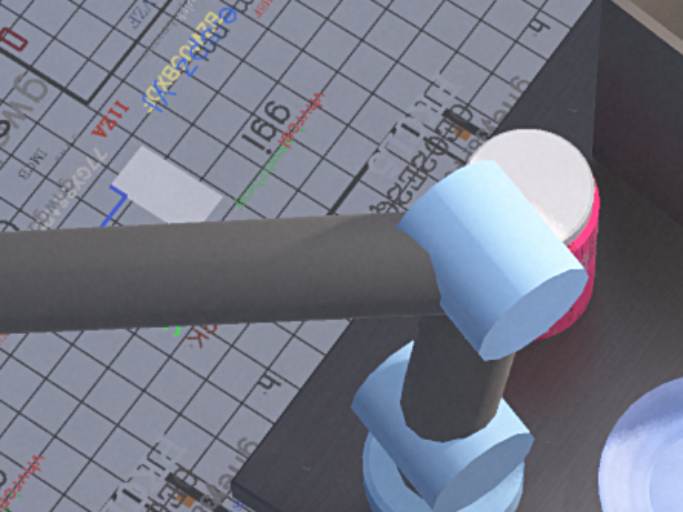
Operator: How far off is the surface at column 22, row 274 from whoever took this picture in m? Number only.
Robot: 2.08
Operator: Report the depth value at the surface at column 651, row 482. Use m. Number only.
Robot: 2.29
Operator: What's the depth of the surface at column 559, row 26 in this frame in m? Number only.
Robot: 3.19
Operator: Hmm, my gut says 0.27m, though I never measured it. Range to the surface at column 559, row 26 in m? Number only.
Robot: 3.19
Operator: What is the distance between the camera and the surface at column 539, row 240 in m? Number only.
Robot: 2.01
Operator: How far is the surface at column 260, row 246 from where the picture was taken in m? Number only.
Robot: 2.05
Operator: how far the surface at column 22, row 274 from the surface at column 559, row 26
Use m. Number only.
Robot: 1.19
